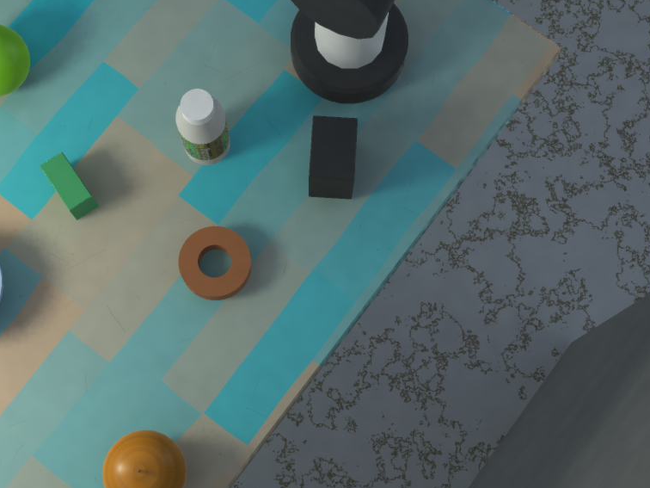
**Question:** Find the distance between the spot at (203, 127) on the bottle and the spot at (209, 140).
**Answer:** It's about 2.1 cm.

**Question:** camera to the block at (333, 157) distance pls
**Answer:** Close to 100.6 cm.

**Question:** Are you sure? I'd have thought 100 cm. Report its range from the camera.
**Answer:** About 100.6 cm from the camera.

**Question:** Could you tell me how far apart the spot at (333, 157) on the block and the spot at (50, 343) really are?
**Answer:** They're about 32.2 cm apart.

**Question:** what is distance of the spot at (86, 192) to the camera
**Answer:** 102.4 cm.

